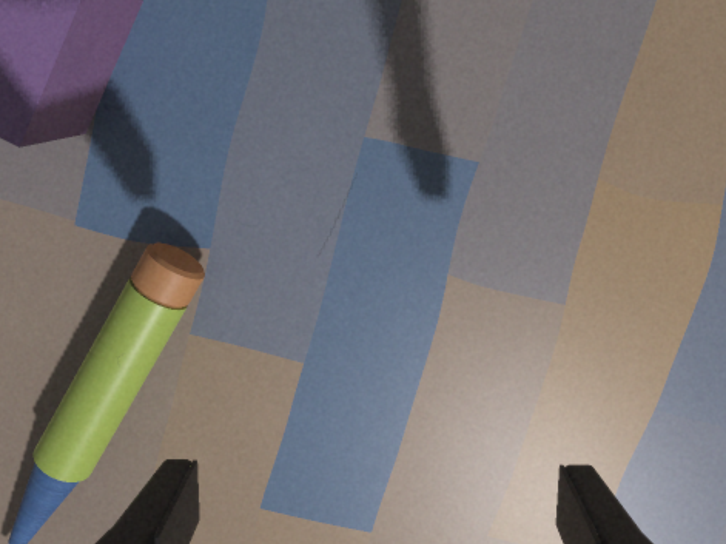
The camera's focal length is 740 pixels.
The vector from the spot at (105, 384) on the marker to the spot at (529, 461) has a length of 4.4 inches.
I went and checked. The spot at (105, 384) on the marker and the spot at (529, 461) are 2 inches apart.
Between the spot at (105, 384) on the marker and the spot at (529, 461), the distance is 2 inches.
